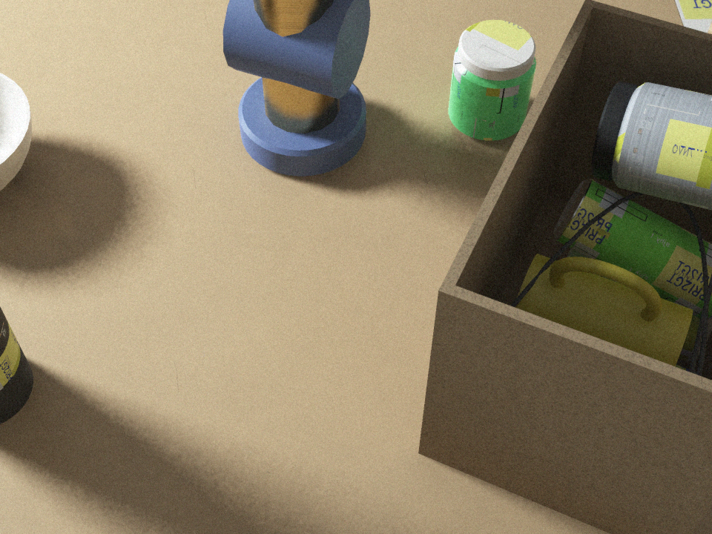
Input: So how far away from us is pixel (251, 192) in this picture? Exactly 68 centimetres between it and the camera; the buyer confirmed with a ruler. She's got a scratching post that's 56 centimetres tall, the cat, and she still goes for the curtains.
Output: 68 centimetres.
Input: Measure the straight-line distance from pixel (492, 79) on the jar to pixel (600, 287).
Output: Approx. 21.1 centimetres.
